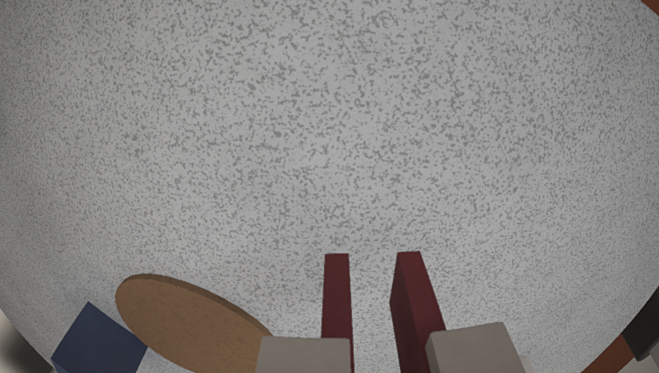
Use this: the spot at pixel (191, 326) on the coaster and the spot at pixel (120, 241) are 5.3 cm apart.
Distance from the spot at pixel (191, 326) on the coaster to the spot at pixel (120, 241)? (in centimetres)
Using the given value, 5.3 cm.

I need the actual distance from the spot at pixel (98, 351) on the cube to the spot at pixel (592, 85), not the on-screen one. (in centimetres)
I get 26.4 cm.

